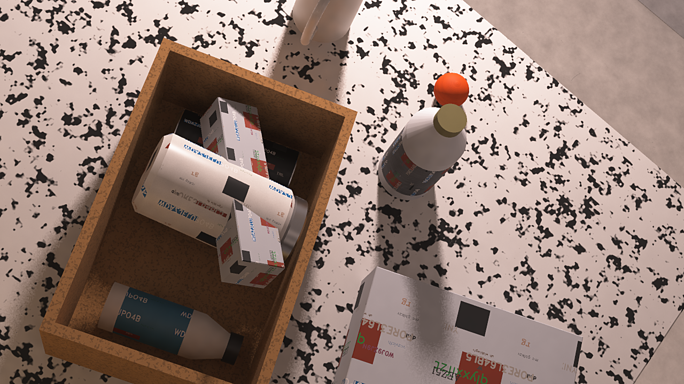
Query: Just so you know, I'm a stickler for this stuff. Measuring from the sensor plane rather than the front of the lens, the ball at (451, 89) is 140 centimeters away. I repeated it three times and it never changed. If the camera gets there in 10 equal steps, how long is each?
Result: 14 centimeters
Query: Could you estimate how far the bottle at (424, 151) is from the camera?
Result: 124.6 centimeters
